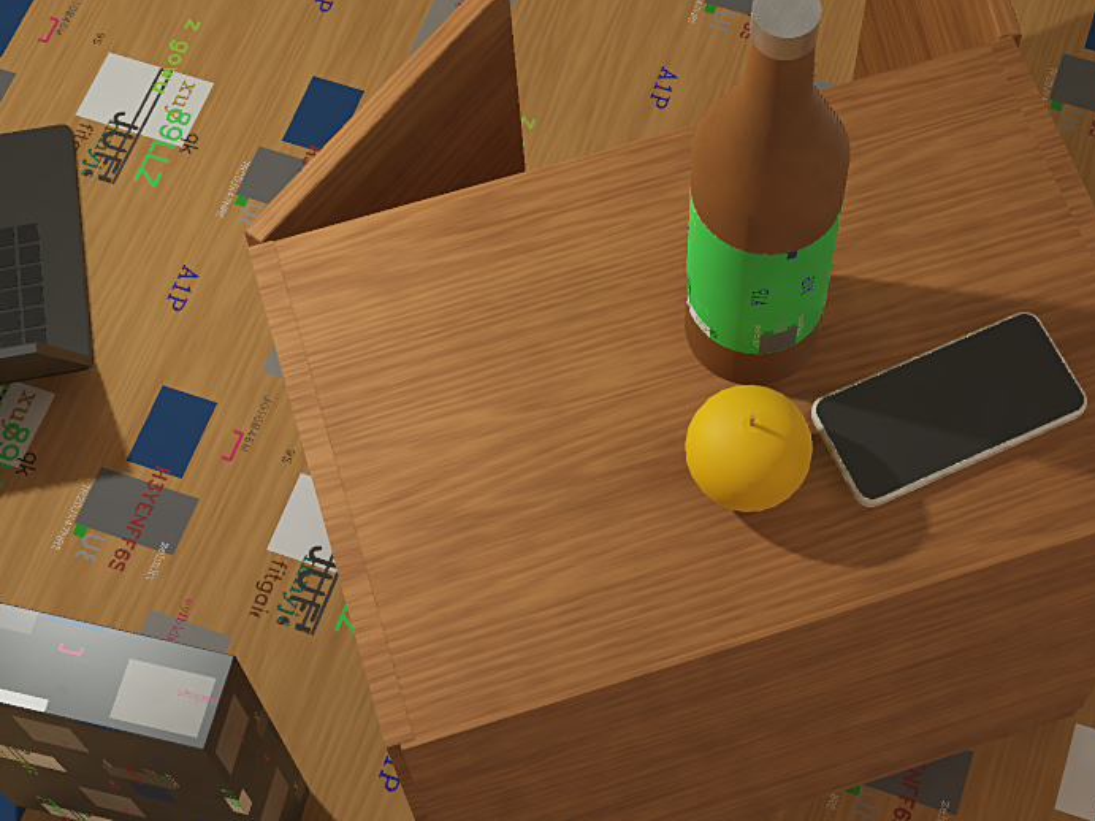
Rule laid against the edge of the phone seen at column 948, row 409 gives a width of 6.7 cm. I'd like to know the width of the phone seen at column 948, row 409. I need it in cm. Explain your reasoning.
Real size ~ 6.7 cm, as given
Answer: 6.7 cm
